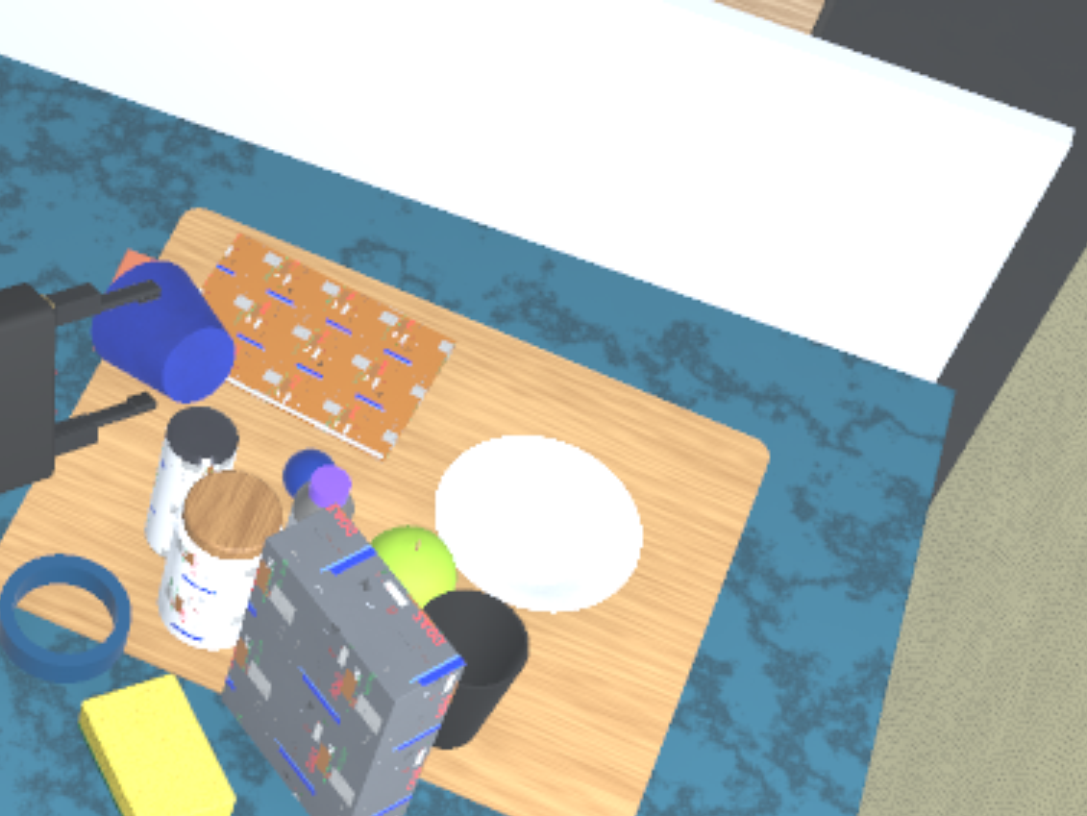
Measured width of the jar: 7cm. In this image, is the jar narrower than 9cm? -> yep
